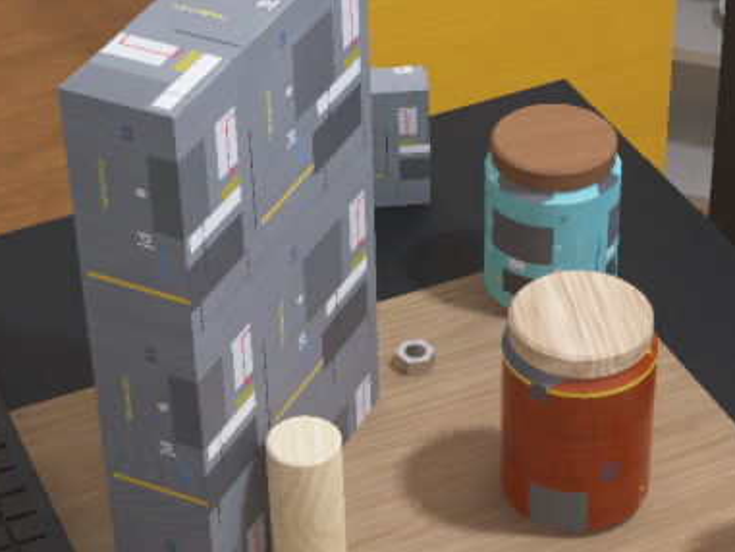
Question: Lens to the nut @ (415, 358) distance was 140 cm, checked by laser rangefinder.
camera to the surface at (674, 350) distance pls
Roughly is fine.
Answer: 140 cm

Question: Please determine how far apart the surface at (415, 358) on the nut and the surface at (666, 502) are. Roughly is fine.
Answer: 19 cm

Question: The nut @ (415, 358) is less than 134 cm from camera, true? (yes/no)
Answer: no

